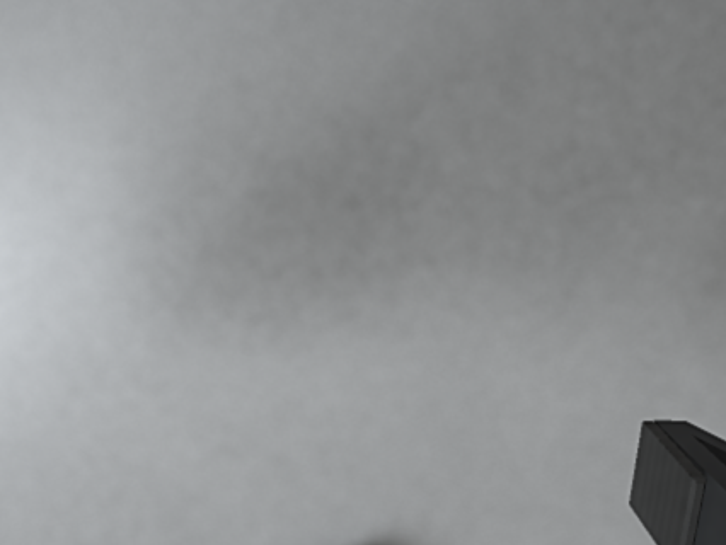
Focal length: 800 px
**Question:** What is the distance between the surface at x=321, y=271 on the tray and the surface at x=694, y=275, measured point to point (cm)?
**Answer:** 6.8 centimetres.

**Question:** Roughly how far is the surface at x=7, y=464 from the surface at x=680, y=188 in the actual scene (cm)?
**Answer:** 14.3 centimetres.

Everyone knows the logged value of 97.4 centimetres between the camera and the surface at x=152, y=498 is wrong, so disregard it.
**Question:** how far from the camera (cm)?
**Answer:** 16.7 centimetres.

